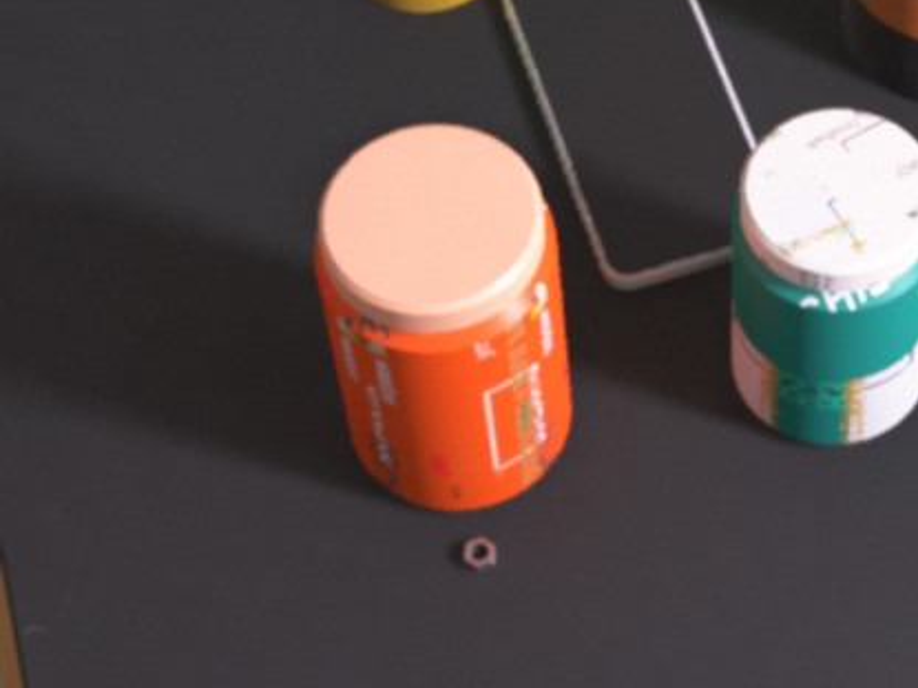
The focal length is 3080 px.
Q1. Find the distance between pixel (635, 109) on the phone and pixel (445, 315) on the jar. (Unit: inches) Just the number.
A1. 8

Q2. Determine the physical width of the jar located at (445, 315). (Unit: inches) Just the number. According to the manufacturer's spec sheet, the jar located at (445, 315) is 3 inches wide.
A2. 3

